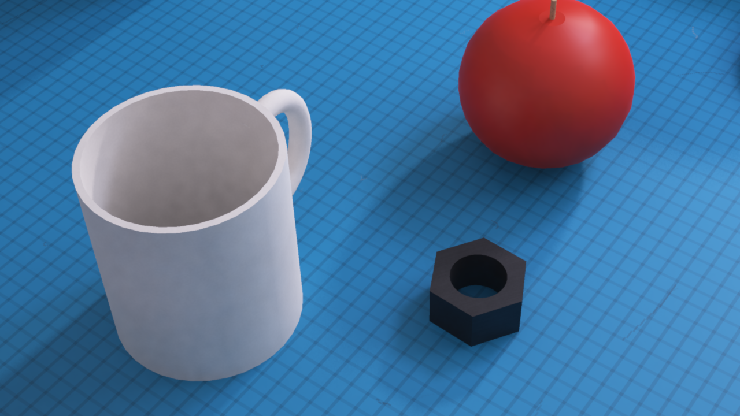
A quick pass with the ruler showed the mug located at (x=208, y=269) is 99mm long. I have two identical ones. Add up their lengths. 198mm
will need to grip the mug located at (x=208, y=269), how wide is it 68mm
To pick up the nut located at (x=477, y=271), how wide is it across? 31mm
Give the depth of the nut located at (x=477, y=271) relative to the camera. 430mm
